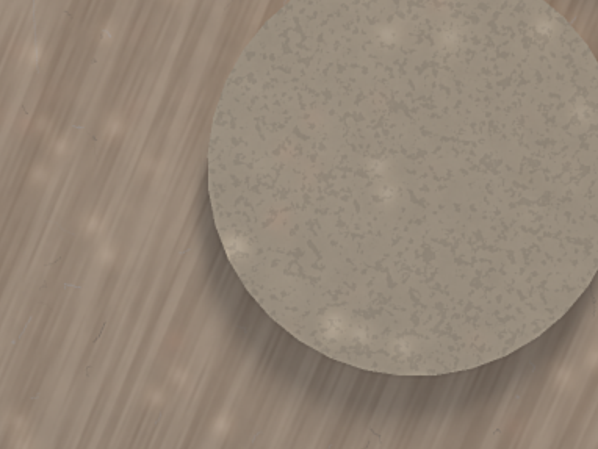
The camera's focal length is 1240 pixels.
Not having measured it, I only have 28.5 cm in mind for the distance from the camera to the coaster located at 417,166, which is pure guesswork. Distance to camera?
28.7 cm
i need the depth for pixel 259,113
28.8 cm
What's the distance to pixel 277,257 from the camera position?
28.9 cm
